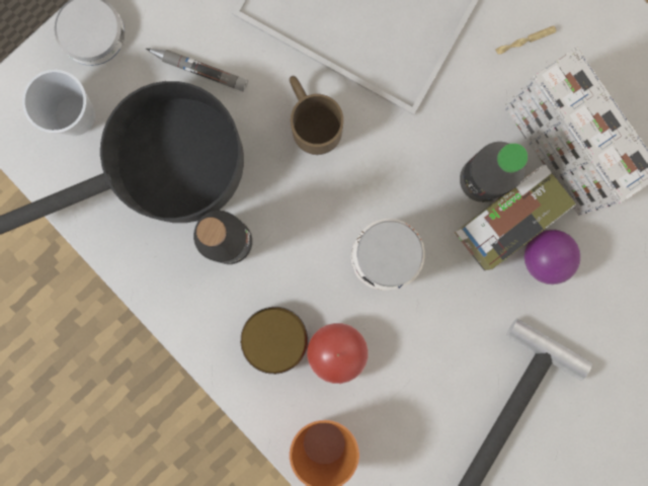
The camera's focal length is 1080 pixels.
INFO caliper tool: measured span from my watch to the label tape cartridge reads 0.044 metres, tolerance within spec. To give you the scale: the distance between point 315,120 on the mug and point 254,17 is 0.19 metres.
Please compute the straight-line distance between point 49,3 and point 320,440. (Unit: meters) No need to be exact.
1.01
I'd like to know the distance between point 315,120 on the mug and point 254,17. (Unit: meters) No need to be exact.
0.19
